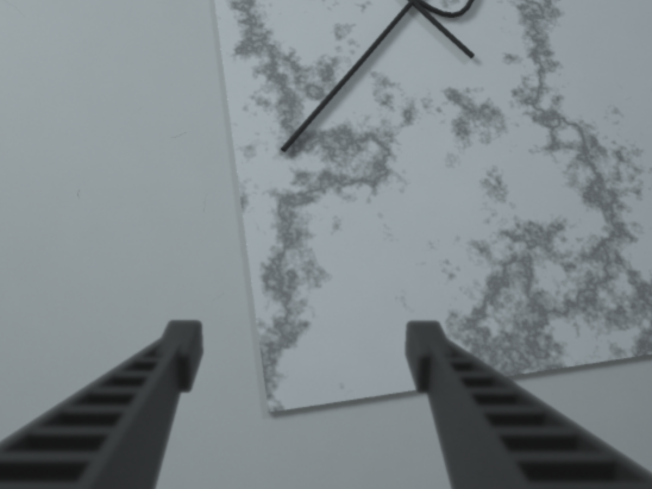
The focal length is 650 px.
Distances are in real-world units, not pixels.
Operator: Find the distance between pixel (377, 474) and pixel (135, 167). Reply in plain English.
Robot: 189 millimeters
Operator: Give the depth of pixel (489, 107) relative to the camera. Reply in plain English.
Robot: Looks like 361 millimeters.
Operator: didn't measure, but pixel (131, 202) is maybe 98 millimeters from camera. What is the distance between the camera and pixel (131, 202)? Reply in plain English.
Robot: Depth: 322 millimeters.
